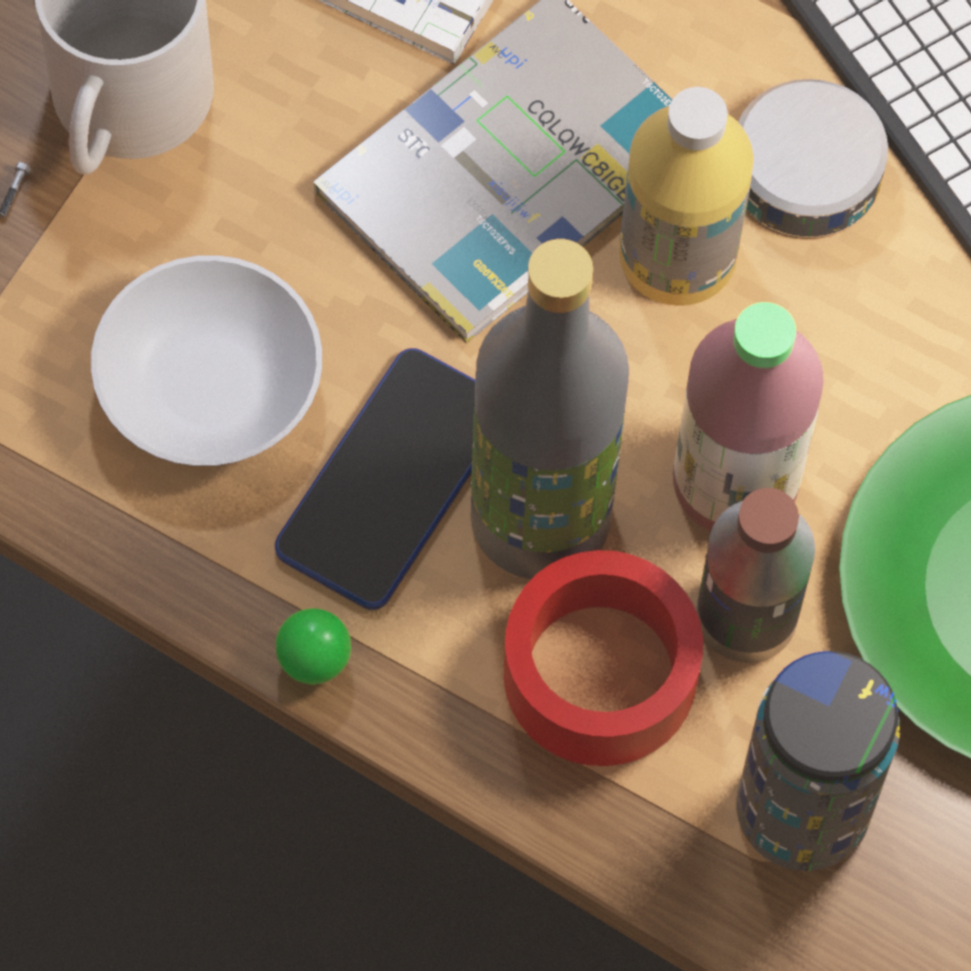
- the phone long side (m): 0.14
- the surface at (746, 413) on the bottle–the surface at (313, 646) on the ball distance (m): 0.26
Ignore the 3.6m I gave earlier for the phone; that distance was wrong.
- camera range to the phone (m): 2.07
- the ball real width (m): 0.04
